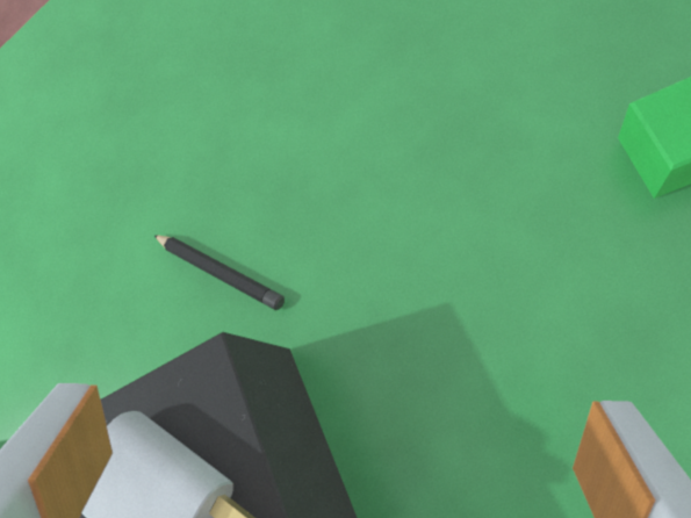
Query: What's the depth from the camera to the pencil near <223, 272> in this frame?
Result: The camera is 10.9 inches from the pencil near <223, 272>.
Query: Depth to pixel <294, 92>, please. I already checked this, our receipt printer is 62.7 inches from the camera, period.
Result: Depth: 11.9 inches.
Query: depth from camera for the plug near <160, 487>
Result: Approximately 6.9 inches.
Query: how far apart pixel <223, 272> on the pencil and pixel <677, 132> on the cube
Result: I'd say 8.3 inches.
